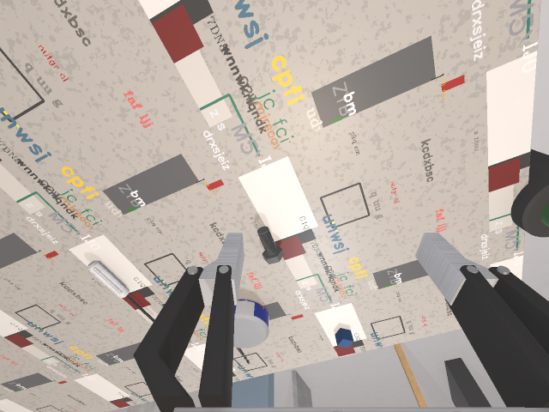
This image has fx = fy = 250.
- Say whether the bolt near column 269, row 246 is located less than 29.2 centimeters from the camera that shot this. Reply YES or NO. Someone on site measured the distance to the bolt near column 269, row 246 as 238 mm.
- YES.
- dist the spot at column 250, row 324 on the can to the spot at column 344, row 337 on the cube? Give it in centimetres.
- 12.4 centimeters.
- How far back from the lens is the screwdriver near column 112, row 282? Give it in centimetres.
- 26.8 centimeters.
